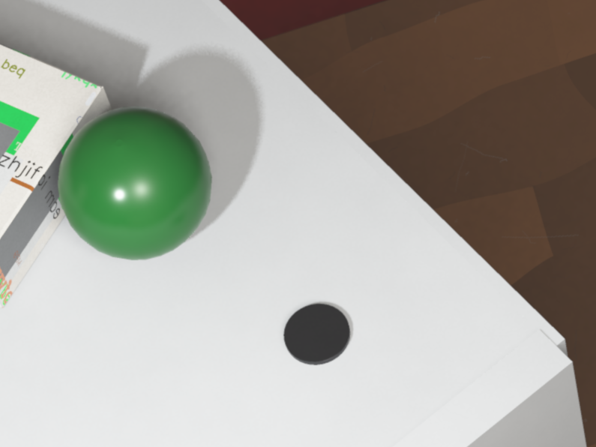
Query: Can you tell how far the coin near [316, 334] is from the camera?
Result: 892 mm
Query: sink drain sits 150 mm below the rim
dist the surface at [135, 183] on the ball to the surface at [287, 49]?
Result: 458 mm
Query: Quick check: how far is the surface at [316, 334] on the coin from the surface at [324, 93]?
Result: 434 mm
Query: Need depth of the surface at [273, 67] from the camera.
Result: 945 mm
